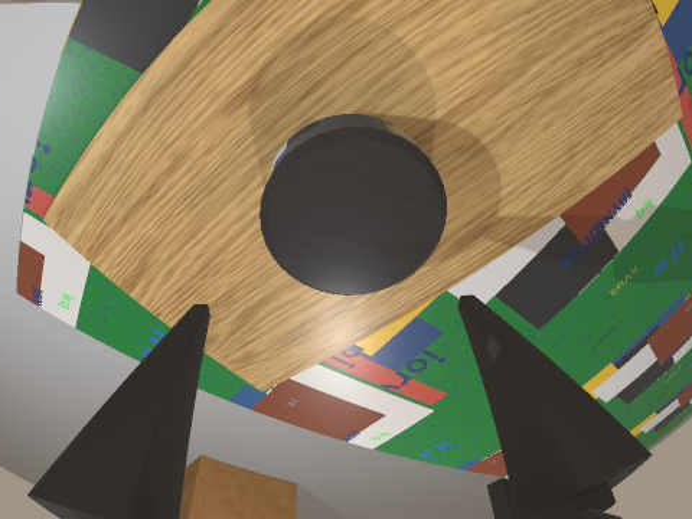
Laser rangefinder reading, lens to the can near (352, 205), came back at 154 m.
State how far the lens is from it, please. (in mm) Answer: About 154 mm, going by the photo. Is 154 m a typo?
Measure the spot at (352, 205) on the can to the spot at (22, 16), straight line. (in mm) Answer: Just about 1004 mm.
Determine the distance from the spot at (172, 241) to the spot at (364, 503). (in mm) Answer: It's about 2511 mm.
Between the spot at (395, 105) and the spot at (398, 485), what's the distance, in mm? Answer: They're about 2270 mm apart.
